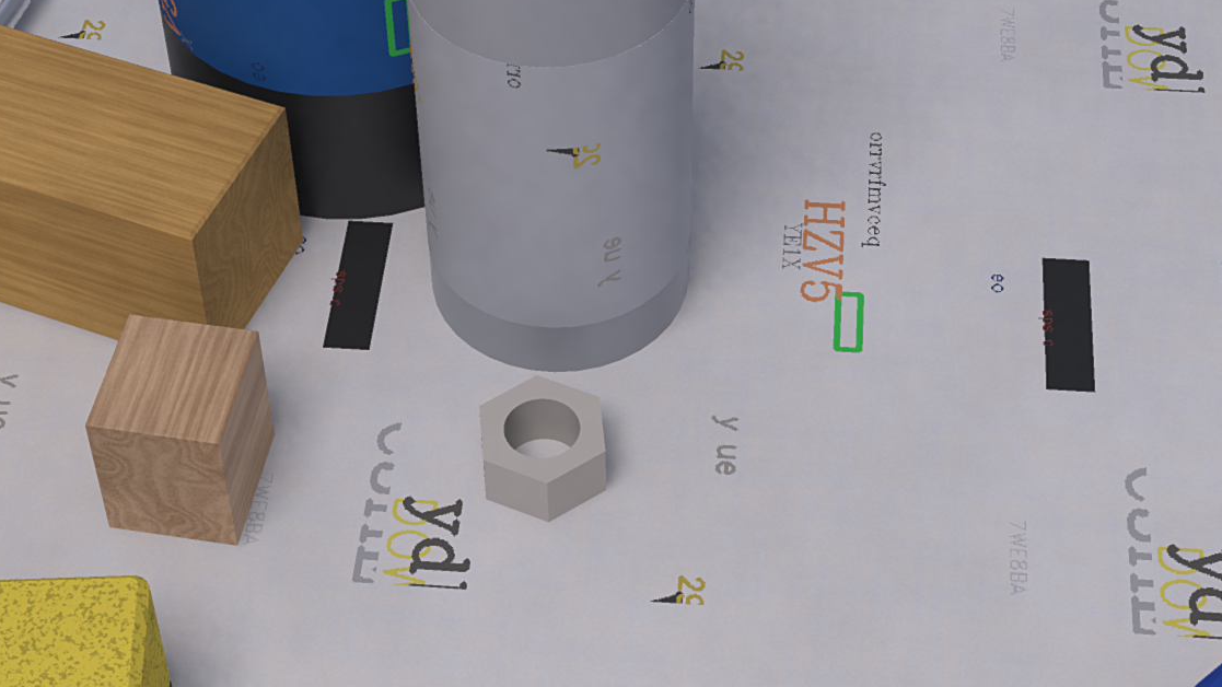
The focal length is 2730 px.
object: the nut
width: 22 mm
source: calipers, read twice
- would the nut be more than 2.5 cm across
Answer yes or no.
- No.
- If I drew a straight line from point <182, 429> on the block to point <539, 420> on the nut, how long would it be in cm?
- Straight line: 6.9 cm.
